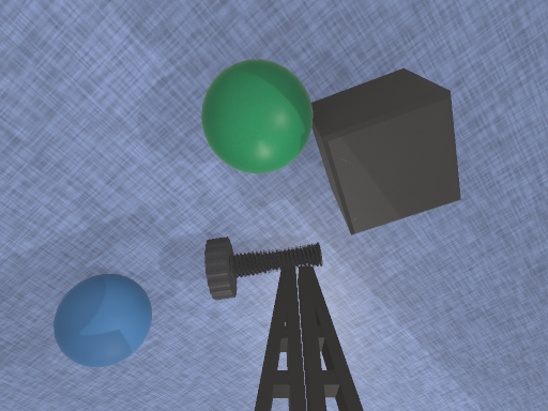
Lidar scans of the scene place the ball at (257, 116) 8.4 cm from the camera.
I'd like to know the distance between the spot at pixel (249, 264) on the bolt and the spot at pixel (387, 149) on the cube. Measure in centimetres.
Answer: 6.3 centimeters.
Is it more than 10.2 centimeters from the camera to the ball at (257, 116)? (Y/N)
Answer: N.
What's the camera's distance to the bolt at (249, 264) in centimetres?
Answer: 12.6 centimeters.
